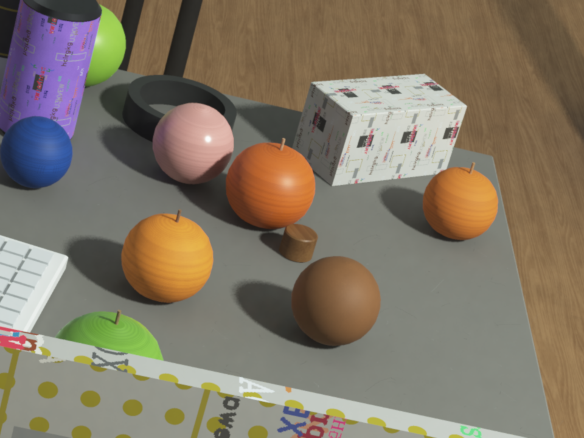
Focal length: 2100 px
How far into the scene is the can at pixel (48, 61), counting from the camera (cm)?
169.2
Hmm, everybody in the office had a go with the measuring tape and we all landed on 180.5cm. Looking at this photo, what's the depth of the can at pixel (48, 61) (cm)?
180.5
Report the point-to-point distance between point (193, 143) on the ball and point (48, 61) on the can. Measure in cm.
14.2
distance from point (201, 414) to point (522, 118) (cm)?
272.2
